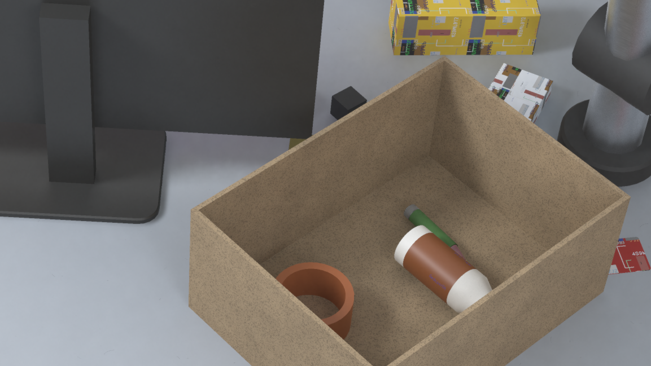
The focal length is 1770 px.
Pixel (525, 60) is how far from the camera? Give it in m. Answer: 2.41
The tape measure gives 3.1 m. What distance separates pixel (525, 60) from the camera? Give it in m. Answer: 3.1
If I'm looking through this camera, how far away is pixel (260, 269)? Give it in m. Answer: 2.44
